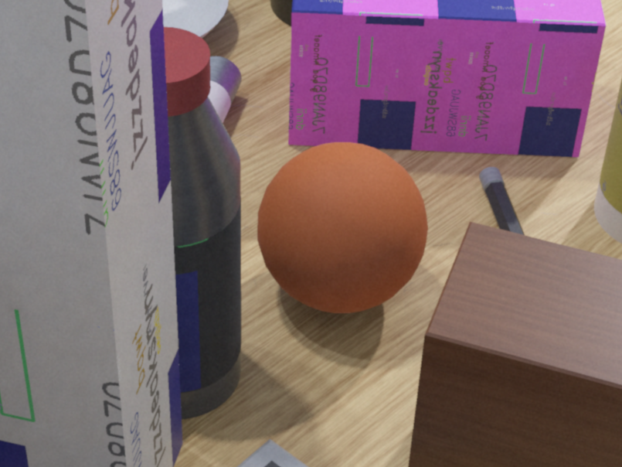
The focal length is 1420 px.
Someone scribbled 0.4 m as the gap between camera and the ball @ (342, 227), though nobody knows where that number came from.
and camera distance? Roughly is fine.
0.52 m
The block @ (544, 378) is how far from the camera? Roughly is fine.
0.44 m
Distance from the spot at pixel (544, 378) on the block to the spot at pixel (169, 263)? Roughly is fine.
0.12 m
